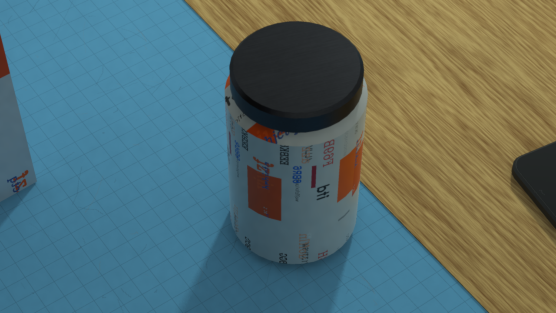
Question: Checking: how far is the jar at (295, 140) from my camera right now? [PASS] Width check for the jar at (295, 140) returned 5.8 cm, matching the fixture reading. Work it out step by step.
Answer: Actual span = 5.8 cm (given)
Edge pixels: (226, 142), (363, 142)
Apparent span = 363 - 226 = 137 px
Focal length ≈ 1170 px
Distance from the camera = focal length × actual span / apparent span = 1170 × 5.8 / 137 = 49.5 cm
